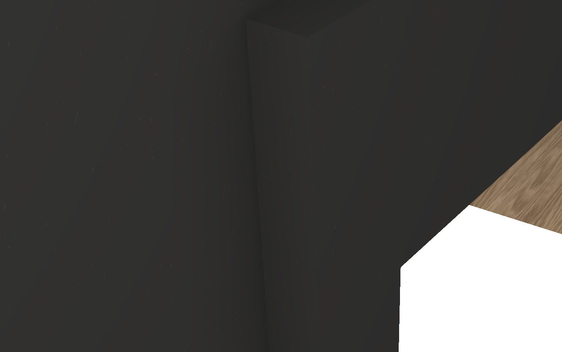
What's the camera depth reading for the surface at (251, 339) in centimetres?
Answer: 39cm.
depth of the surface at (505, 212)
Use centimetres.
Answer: 207.7cm.
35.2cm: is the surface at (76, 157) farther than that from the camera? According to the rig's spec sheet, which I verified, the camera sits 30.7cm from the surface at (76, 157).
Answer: No.
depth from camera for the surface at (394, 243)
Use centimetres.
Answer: 43cm.
